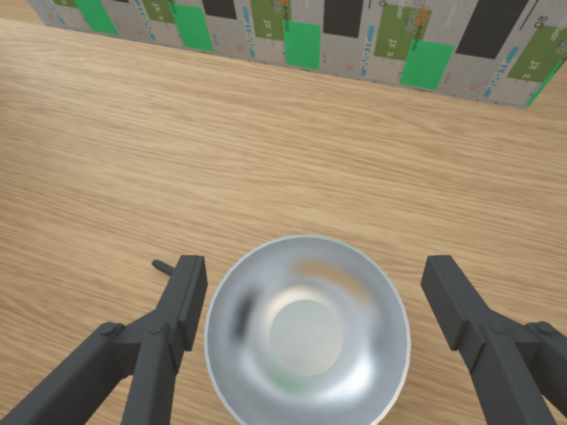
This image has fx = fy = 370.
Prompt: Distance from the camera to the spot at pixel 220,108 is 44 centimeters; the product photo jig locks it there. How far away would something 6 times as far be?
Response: 264 centimeters.

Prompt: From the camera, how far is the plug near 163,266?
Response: 35.1 centimeters.

